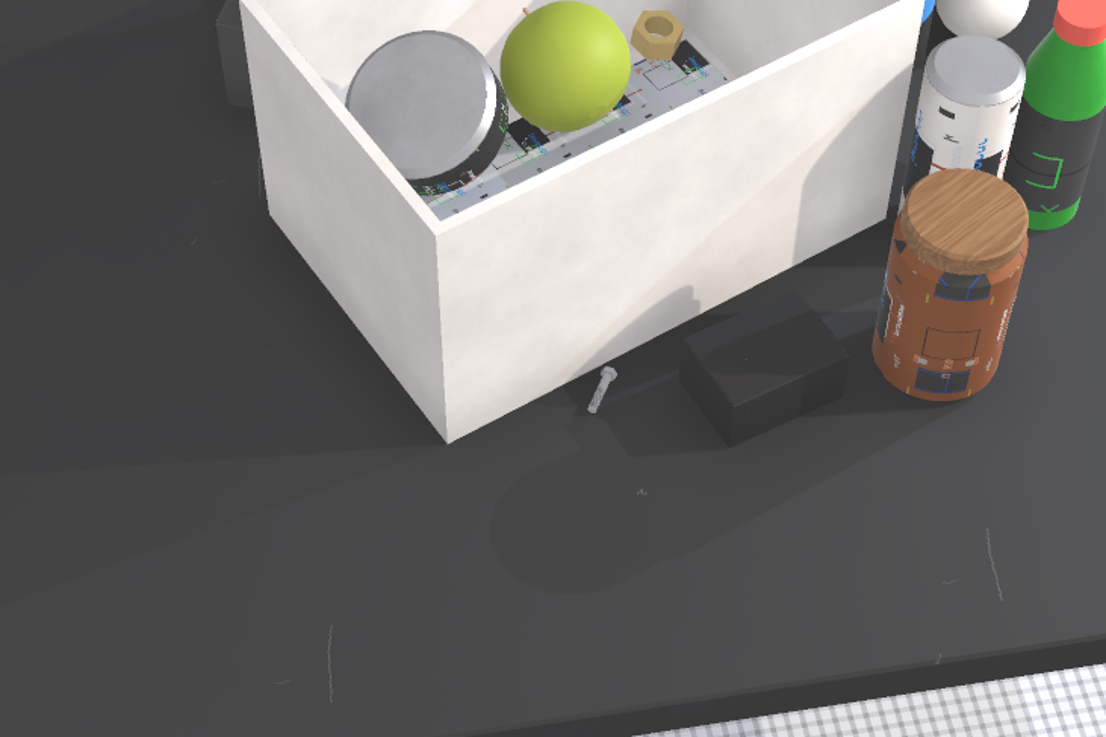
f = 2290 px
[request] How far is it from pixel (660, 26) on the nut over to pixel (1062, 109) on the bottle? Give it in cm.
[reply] Approximately 23.1 cm
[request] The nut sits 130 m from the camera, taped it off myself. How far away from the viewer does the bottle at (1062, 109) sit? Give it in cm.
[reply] Approximately 125 cm
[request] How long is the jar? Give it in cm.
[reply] Approximately 12.9 cm
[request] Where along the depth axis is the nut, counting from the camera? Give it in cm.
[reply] That 130 m doesn't fit this picture. I'd estimate 131.2 cm.
